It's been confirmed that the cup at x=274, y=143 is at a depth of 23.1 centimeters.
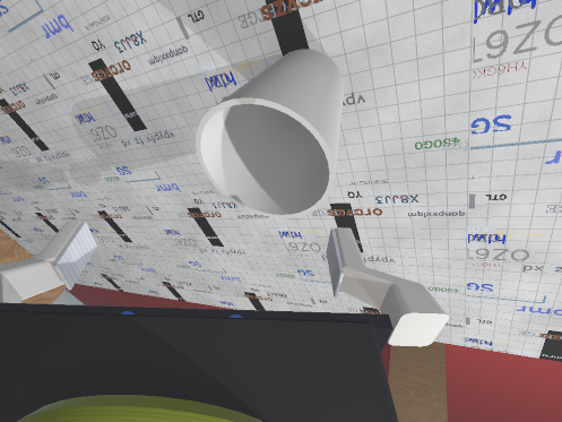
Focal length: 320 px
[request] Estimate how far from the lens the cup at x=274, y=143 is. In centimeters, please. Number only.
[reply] 23.1
